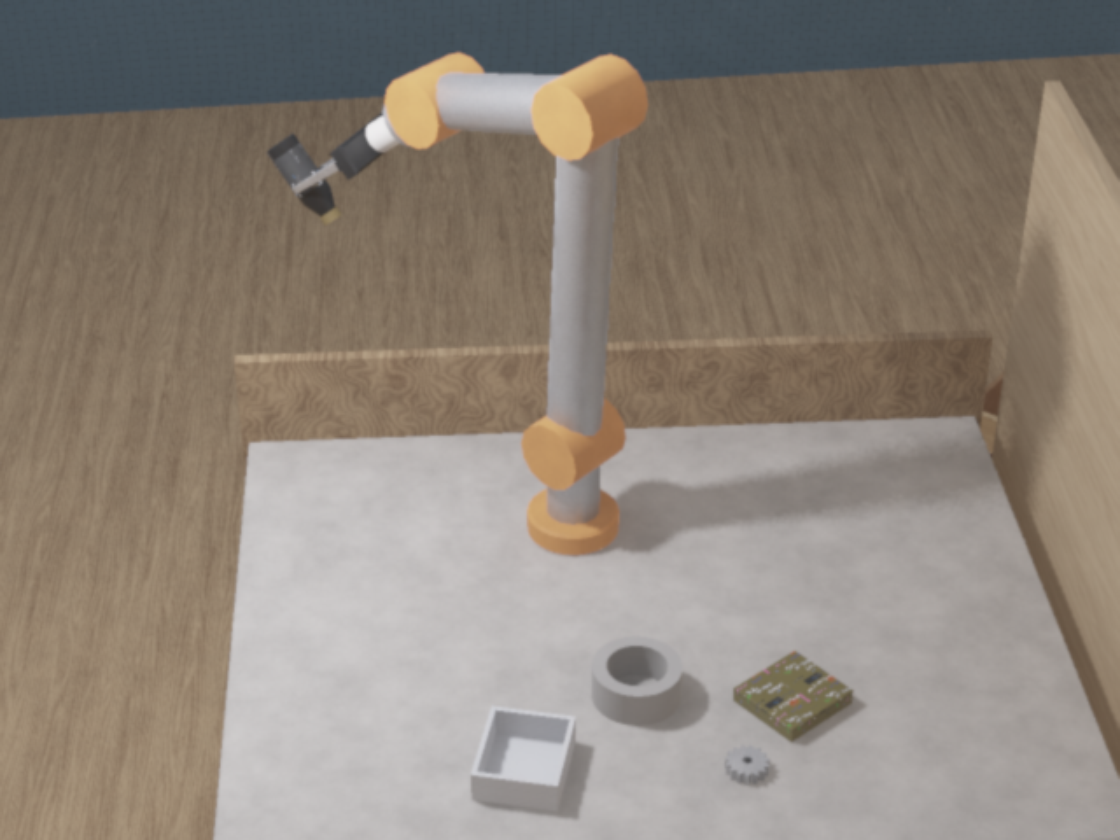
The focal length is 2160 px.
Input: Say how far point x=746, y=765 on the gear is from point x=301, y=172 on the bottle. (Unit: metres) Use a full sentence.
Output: A straight line from point x=746, y=765 on the gear to point x=301, y=172 on the bottle would be 1.04m long.
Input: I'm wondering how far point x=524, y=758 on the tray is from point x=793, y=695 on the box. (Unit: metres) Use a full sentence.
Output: Measured in 3D, the distance from point x=793, y=695 on the box to point x=524, y=758 on the tray is 0.34m.
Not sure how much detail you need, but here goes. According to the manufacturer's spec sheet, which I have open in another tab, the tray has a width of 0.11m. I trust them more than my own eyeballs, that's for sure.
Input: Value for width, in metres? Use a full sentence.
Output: Width-wise, the tray comes in at 0.11m.
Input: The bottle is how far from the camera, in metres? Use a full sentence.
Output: The distance from the camera to the bottle is 2.94m.
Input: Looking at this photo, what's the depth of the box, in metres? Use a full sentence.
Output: The scene depth at the box is 2.6m.
